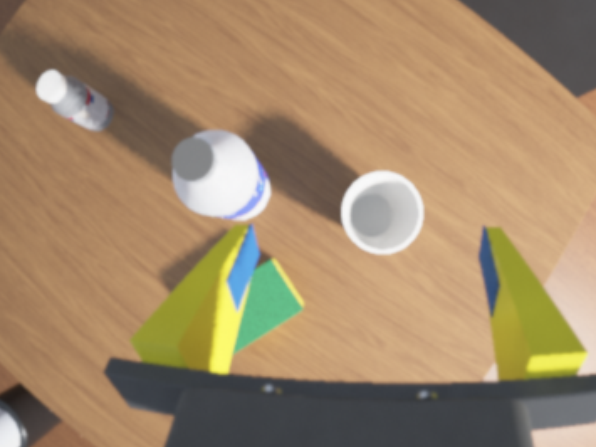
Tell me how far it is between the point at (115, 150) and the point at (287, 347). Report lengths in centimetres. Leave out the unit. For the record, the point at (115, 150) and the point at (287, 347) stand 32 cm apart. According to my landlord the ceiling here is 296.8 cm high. 32
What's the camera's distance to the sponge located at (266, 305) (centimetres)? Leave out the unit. 47.2
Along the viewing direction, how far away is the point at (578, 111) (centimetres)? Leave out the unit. 50.6
